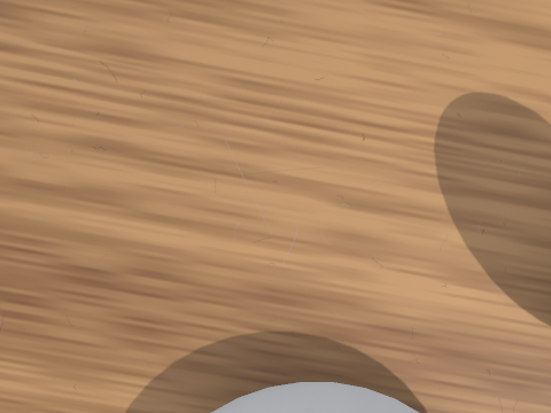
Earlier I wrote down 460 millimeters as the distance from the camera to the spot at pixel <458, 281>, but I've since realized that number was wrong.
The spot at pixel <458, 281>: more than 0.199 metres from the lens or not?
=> yes
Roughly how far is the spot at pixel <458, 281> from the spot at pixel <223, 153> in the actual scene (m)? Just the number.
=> 0.13
